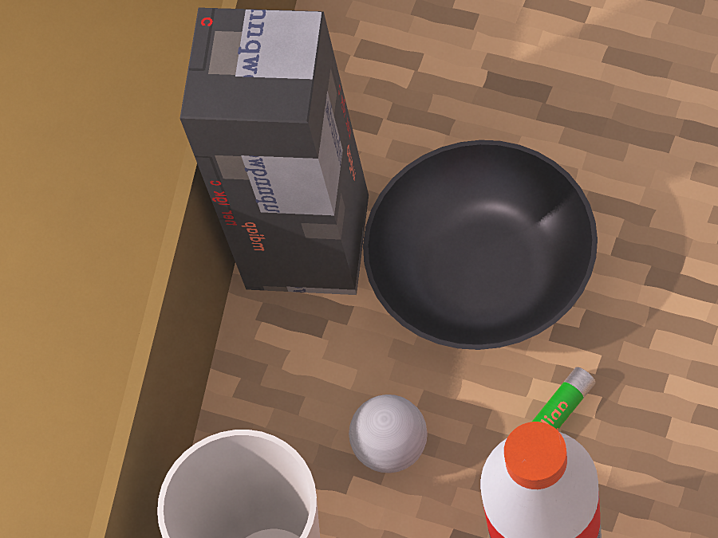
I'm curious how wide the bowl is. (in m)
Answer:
0.131
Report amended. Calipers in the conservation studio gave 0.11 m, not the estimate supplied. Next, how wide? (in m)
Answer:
0.11
